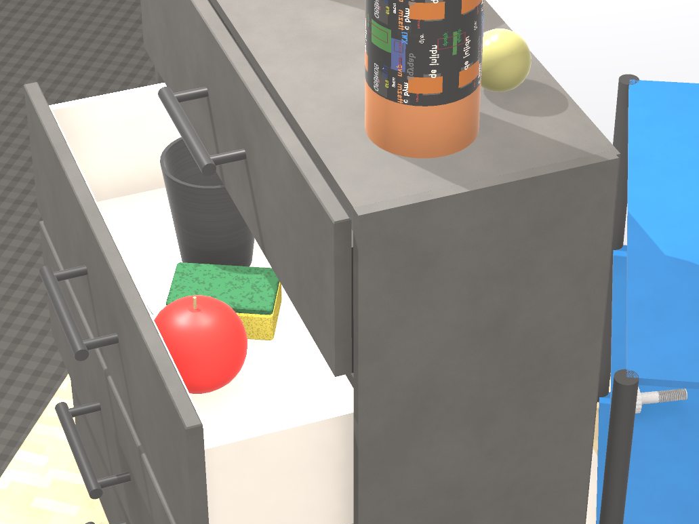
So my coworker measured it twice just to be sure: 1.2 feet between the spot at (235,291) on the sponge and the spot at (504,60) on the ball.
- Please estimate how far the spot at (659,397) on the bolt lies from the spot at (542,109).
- 1.4 feet
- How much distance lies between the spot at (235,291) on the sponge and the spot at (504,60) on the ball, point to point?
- 1.2 feet
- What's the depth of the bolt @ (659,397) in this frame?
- 5.7 feet
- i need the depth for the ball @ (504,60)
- 4.6 feet
